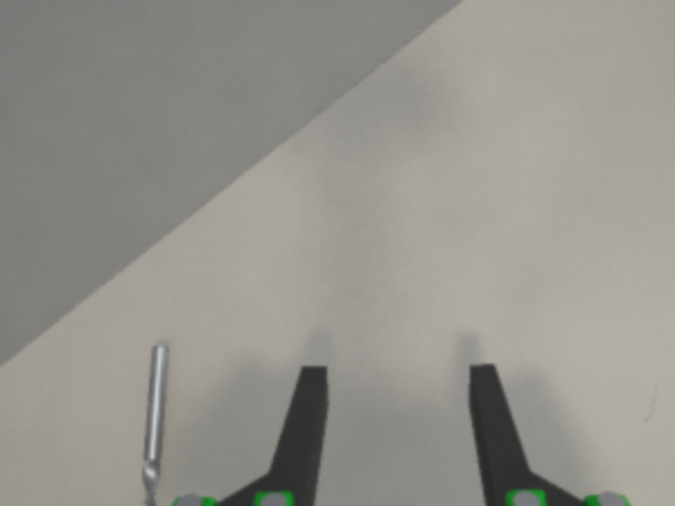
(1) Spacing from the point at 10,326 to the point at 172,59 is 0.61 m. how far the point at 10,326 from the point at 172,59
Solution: 0.61 m
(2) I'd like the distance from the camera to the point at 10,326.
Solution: 1.296 m
